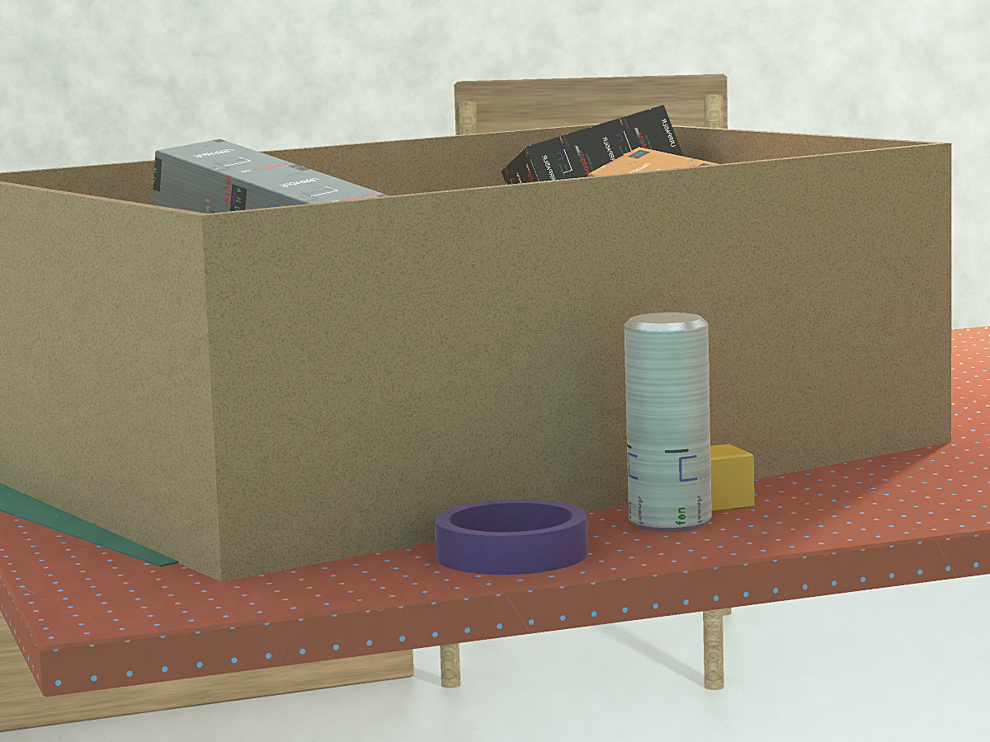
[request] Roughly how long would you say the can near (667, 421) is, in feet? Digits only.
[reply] 0.5
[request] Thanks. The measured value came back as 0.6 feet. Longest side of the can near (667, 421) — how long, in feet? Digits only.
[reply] 0.6
